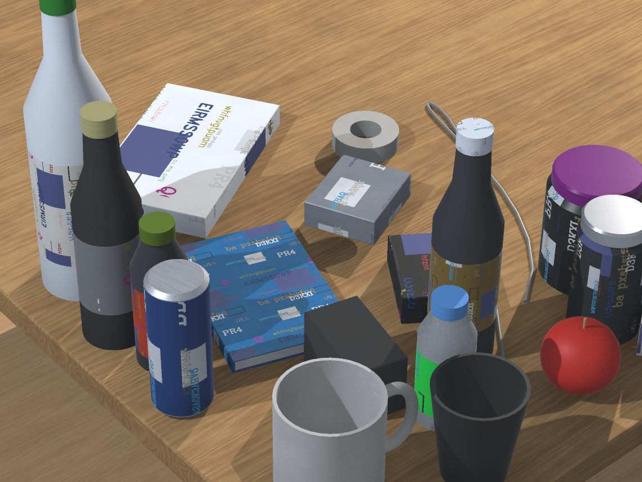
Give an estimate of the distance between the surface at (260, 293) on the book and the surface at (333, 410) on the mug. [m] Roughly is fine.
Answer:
0.2 meters
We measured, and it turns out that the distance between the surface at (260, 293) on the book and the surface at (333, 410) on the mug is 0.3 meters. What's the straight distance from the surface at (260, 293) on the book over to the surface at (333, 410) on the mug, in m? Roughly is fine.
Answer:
0.3 meters
